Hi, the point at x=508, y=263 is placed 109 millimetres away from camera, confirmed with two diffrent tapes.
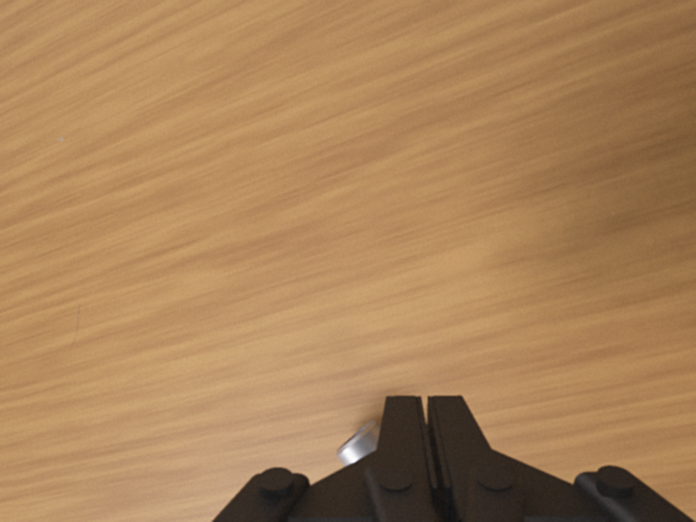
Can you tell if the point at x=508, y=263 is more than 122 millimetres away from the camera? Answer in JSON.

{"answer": false}

